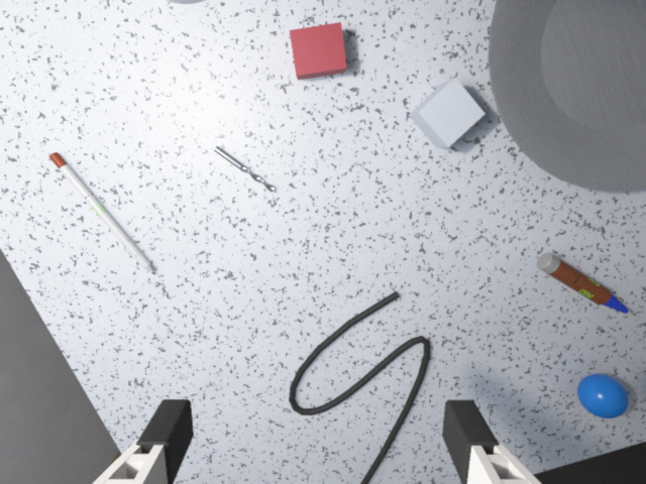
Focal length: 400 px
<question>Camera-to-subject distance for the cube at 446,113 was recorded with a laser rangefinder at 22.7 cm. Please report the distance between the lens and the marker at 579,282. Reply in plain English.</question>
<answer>26.8 cm.</answer>
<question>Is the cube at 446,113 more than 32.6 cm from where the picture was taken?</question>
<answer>No.</answer>
